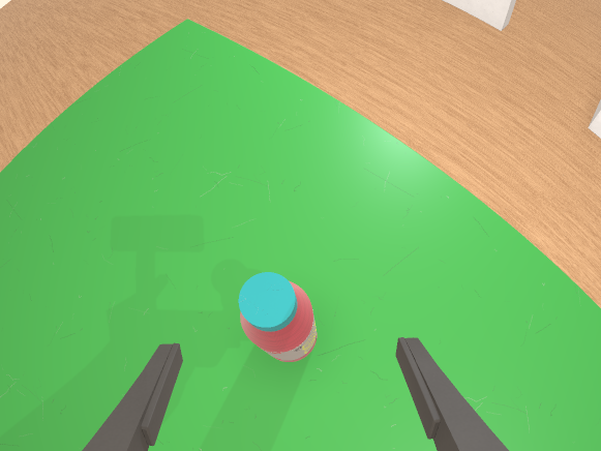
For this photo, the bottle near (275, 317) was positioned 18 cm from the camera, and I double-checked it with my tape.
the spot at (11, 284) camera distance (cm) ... 32
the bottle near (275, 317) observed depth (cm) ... 18
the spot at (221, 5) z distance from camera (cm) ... 184
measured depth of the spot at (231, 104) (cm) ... 39
